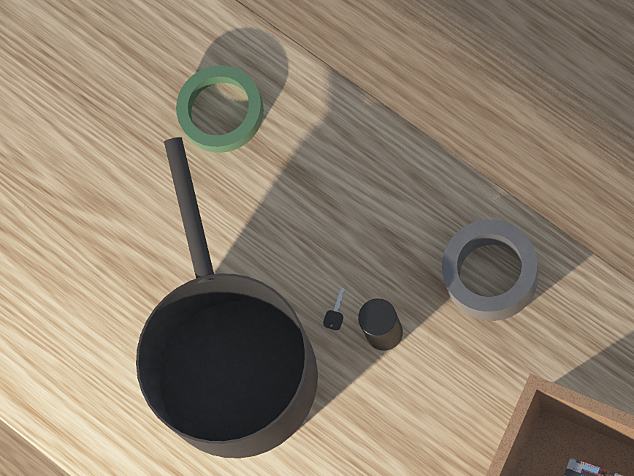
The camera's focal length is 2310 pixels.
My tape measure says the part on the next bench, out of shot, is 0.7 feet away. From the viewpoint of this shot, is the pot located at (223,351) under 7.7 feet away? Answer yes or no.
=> no
